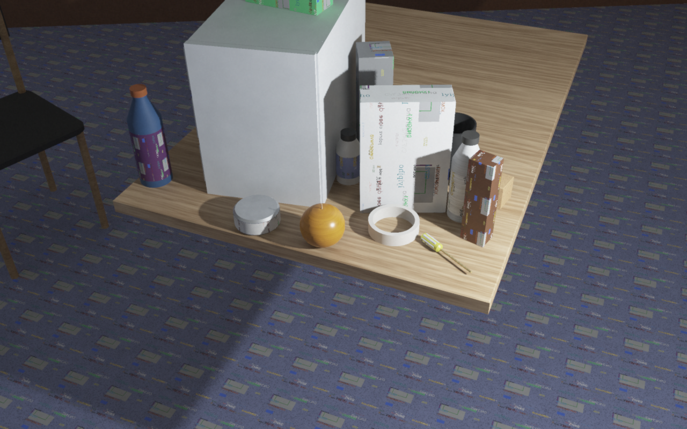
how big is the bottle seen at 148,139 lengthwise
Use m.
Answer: Somewhere around 0.21 metres.
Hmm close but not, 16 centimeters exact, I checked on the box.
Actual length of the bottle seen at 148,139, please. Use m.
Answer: 0.16 metres.
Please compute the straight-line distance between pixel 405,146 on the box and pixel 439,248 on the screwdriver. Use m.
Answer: It comes to 0.14 metres.
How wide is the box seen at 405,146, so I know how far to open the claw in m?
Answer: 0.12 metres
